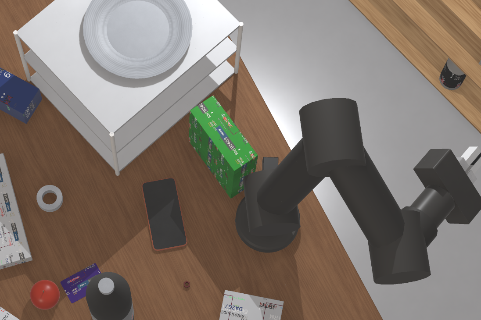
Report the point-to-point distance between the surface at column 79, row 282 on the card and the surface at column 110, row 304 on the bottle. They're about 0.29 m apart.
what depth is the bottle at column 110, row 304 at 2.72 m from the camera.
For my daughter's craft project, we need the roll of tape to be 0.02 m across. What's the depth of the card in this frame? Looks like 3 m.
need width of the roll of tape 0.06 m, roughly.
